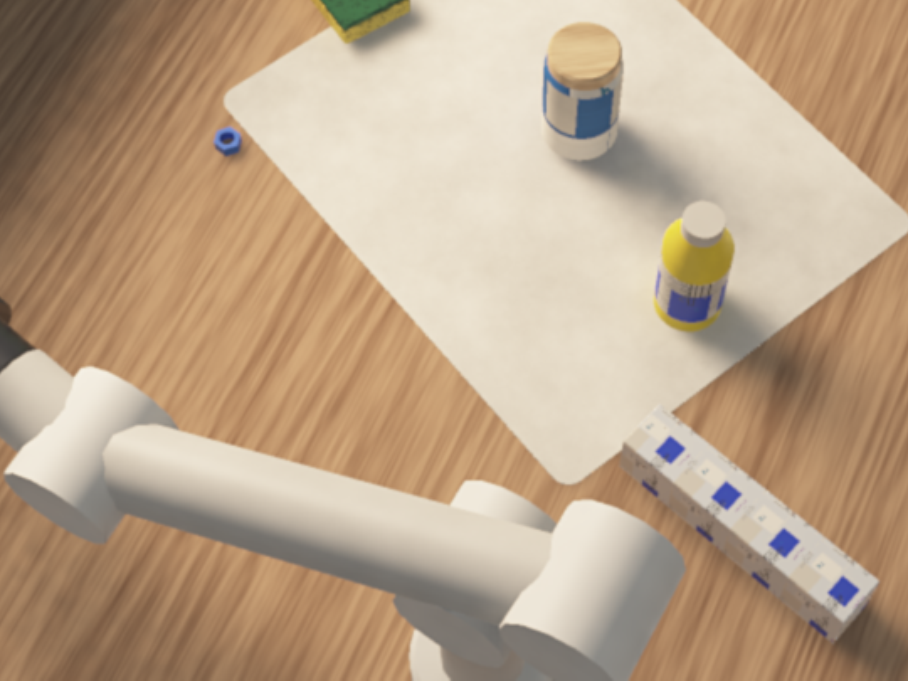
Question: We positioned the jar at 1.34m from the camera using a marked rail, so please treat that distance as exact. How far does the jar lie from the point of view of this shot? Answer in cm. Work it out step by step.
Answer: Depth ≈ 134.0 cm (as stated)
There's nothing to calculate: the depth is 134.0 cm.
